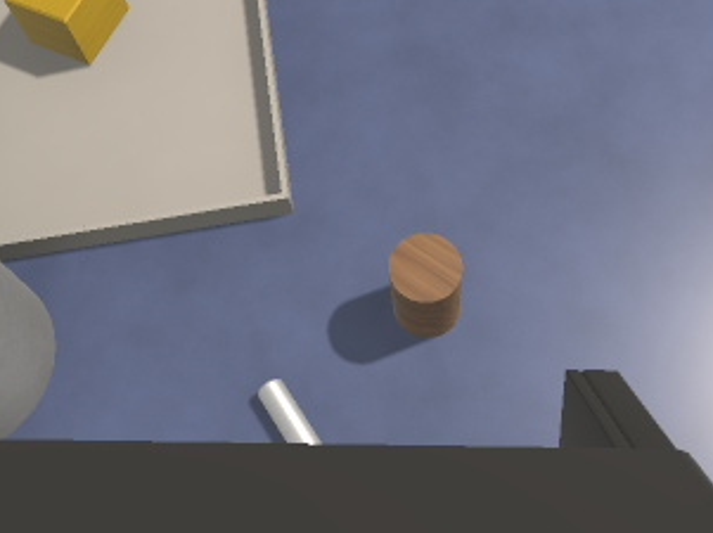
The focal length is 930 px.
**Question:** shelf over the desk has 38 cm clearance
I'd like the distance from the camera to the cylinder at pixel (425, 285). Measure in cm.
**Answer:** 38 cm

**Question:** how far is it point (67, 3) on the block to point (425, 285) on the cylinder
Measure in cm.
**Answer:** 23 cm

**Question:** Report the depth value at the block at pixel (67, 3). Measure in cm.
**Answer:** 44 cm

